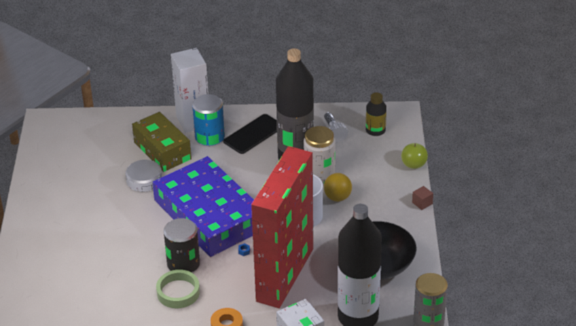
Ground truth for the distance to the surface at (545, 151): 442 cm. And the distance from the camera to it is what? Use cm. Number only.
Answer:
442
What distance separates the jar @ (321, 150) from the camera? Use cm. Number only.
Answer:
326
